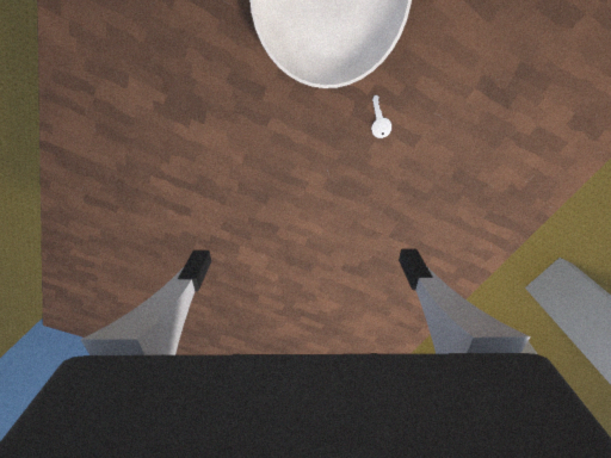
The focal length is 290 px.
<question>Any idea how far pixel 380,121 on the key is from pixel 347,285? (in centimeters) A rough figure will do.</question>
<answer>28 cm</answer>
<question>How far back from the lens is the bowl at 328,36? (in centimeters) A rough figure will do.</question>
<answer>33 cm</answer>
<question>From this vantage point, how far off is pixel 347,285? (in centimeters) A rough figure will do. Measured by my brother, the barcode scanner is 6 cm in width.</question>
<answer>51 cm</answer>
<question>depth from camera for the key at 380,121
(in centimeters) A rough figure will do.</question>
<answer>37 cm</answer>
